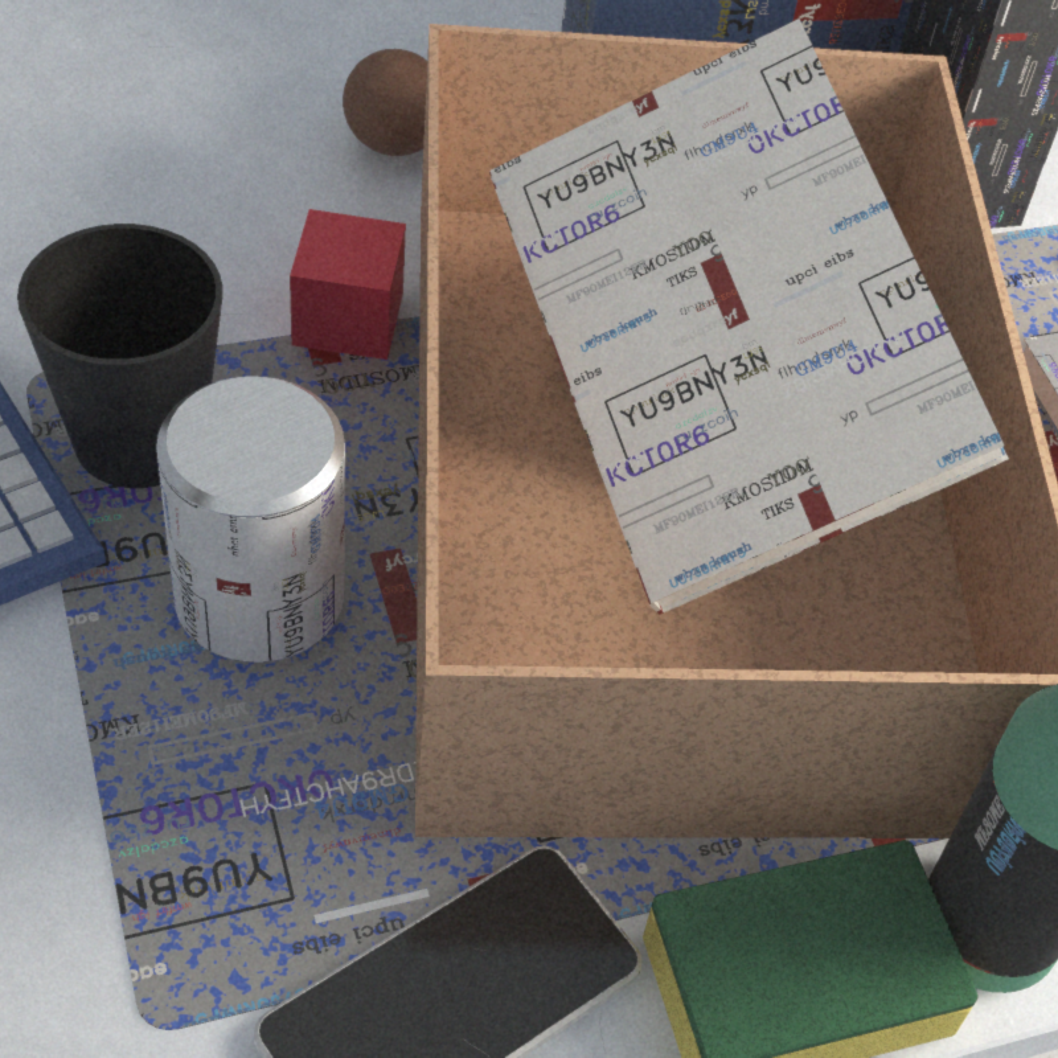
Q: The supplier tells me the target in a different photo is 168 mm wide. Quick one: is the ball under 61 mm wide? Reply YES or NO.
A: YES
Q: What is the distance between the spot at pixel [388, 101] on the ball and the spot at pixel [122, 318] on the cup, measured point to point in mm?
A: 206
